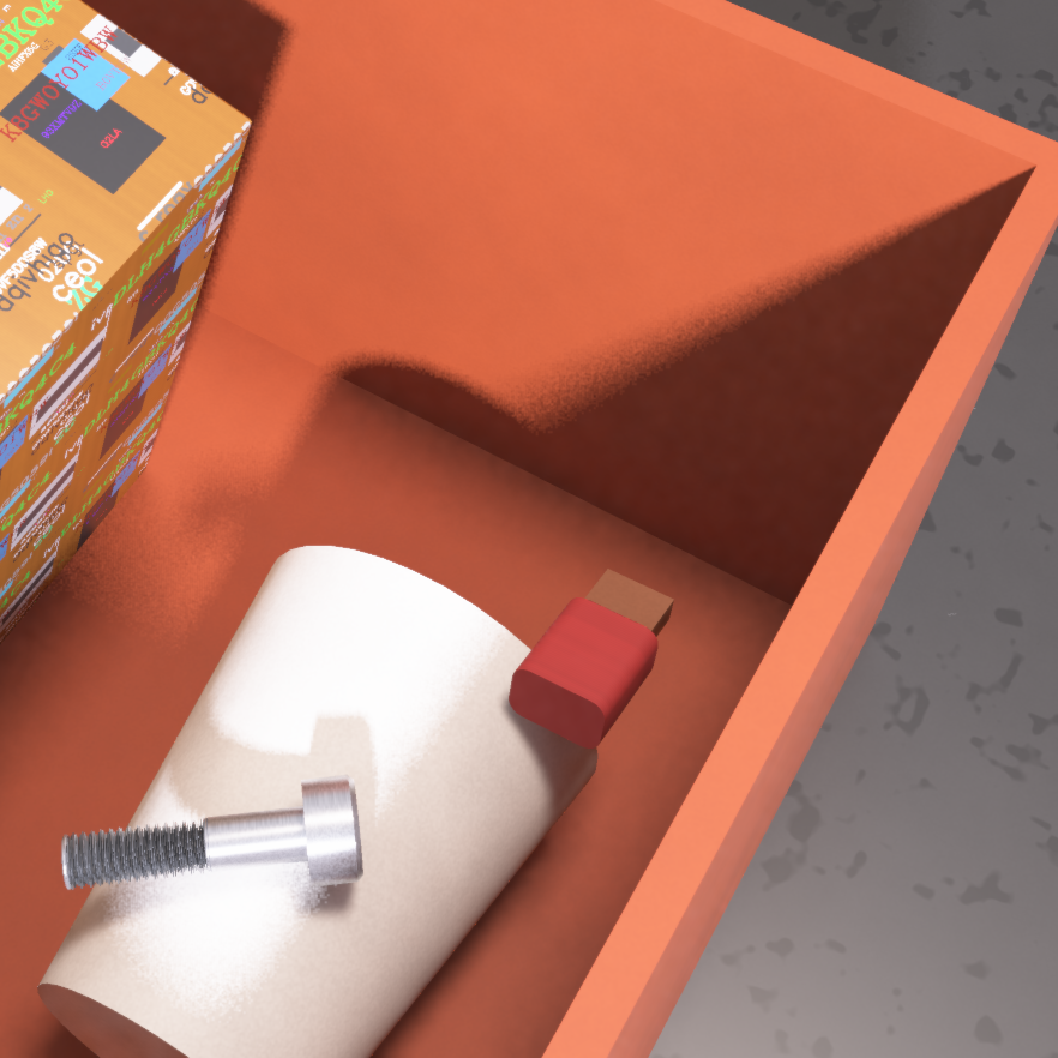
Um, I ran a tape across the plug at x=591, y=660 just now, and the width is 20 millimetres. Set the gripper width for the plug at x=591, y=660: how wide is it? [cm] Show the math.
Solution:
Physical span ≈ 2.0 cm (given)
There's nothing to calculate: the width is 2.0 cm.
